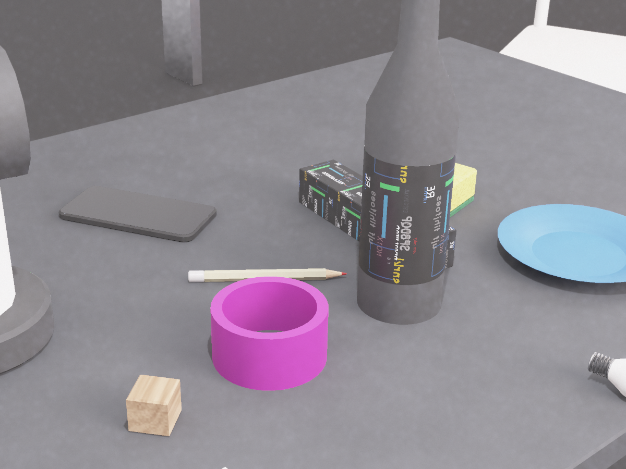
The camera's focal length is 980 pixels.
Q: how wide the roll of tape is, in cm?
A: I'd say 9 centimeters.
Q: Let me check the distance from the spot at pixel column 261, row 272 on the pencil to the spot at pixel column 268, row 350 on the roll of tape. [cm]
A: I get 17 centimeters.
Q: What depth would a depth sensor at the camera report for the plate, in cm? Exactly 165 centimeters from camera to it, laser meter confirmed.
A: The answer is 165 centimeters.
